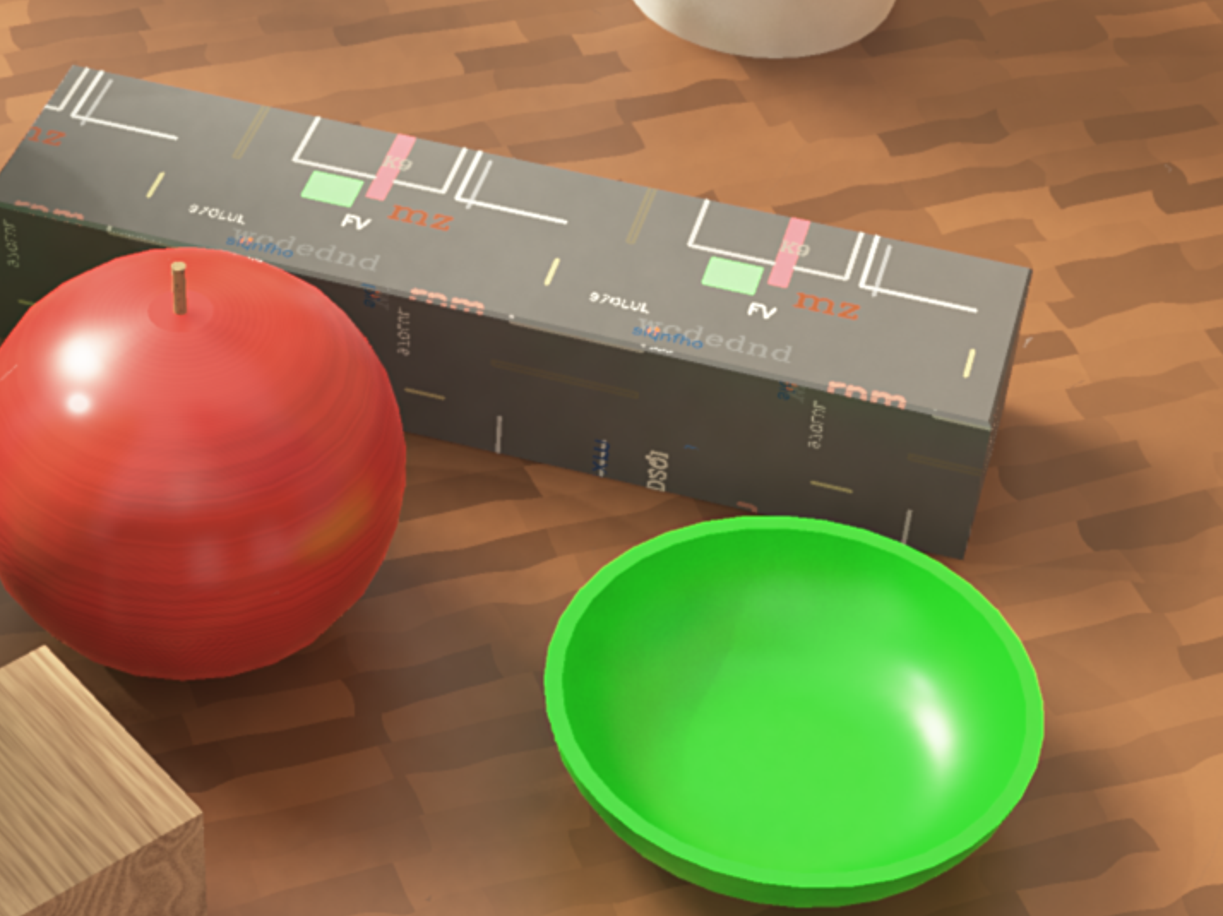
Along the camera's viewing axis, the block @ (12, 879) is 47.5 centimeters out.
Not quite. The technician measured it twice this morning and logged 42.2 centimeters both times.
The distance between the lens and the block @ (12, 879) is 42.2 centimeters.
